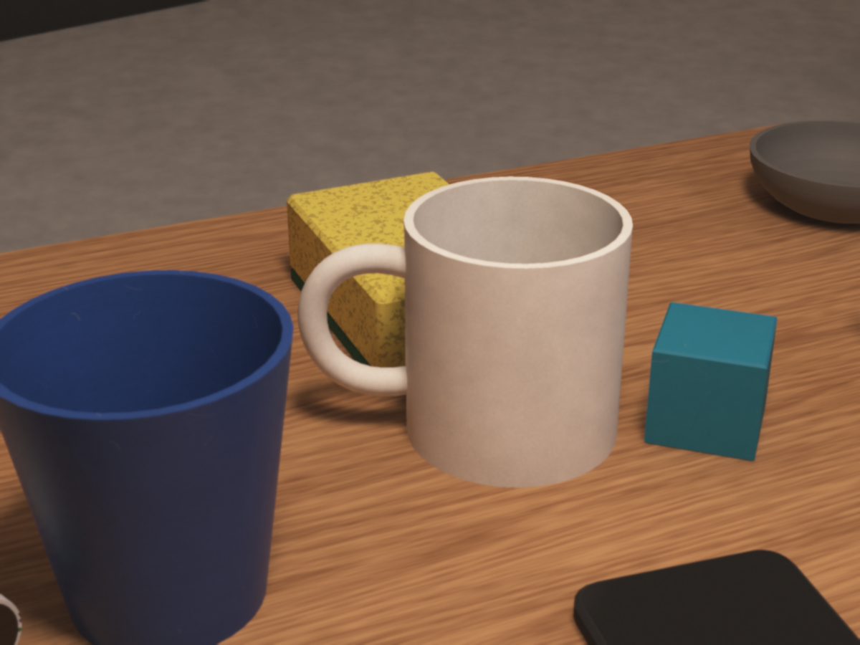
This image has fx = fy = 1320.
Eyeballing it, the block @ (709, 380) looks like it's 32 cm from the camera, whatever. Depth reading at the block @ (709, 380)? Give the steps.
Actual span ~ 3.9 cm
Edges: (650, 373), (766, 389)
Span in the image = sqrt((766 - 650)**2 + (389 - 373)**2) = 117 px
Depth = focal length * actual span / span in the image = 1320 * 3.9 / 117 = 44.0 cm
